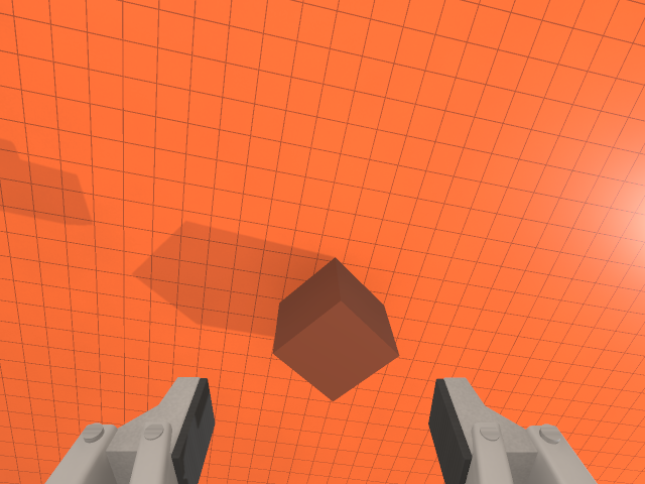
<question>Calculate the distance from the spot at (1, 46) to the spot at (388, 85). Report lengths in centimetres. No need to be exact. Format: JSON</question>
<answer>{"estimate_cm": 15}</answer>
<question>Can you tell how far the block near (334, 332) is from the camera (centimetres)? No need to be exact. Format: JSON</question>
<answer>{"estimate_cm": 16}</answer>
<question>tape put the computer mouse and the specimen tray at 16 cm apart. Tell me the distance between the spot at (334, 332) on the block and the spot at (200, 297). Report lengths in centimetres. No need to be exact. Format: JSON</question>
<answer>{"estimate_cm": 7}</answer>
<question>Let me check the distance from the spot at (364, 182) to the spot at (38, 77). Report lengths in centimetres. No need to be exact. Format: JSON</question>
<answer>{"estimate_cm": 13}</answer>
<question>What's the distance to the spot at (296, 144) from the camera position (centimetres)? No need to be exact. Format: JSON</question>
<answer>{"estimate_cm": 16}</answer>
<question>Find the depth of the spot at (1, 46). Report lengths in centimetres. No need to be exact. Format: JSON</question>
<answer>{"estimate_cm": 14}</answer>
